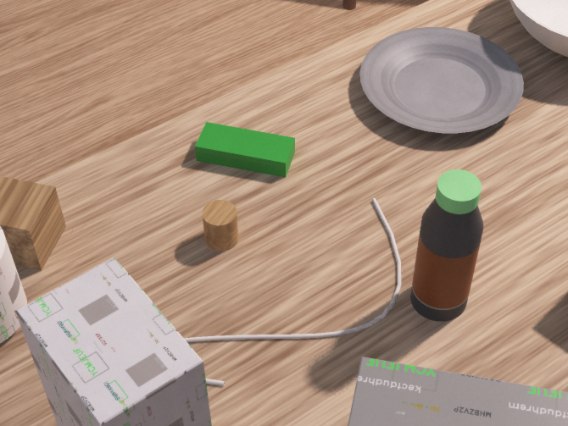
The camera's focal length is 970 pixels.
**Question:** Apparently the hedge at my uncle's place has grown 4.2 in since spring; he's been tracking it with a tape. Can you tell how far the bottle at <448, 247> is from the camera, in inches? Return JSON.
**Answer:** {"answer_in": 26.6}

